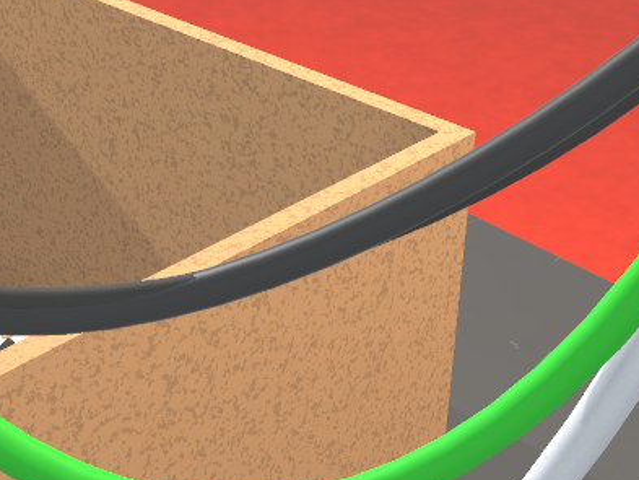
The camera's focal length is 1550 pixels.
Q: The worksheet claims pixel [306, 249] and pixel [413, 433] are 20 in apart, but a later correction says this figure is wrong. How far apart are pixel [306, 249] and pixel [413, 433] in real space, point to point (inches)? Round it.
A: about 16 in
